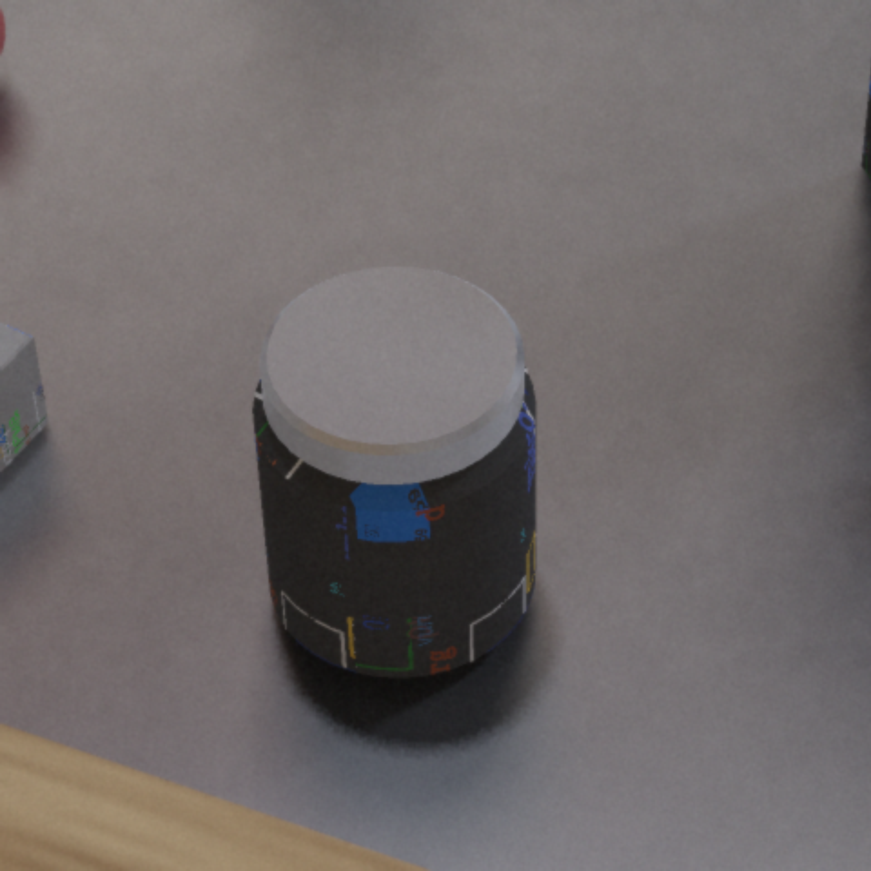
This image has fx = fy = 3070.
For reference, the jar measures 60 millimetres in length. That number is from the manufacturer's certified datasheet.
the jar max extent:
60 millimetres
